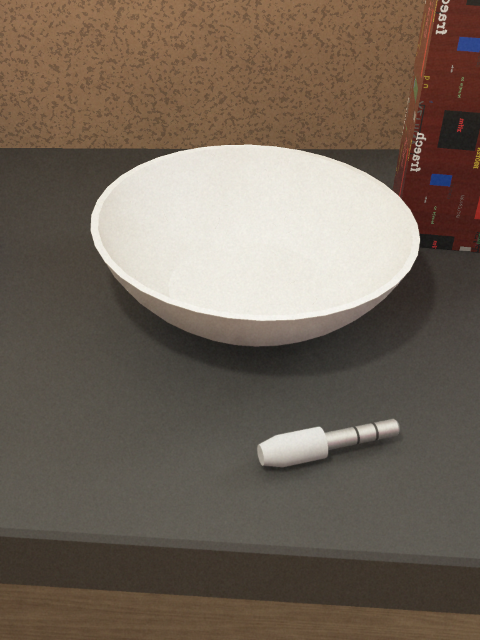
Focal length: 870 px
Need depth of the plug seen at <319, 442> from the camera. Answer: 30.7 centimetres
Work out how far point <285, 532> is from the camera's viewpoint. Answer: 28.8 centimetres
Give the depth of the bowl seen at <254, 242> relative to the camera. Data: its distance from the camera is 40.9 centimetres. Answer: 40.9 centimetres
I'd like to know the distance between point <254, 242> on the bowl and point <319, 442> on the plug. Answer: 13.5 centimetres
